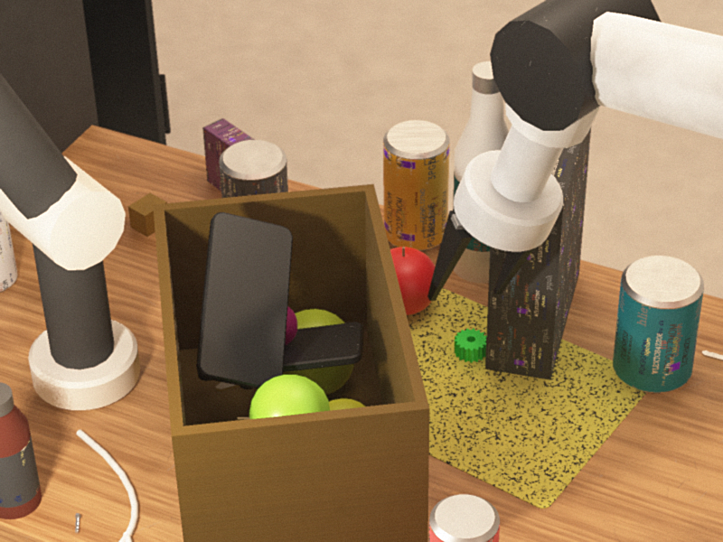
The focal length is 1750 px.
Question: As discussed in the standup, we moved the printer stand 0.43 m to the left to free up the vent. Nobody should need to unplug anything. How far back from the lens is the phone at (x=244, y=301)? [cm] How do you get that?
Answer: Actual size ≈ 7.5 cm
Endpoints: (203, 297), (287, 305)
Apparent size = √((287 − 203)² + (305 − 297)²) = 84 px
Depth = focal length × actual size / apparent size = 1750 × 7.5 / 84 = 156.2 cm
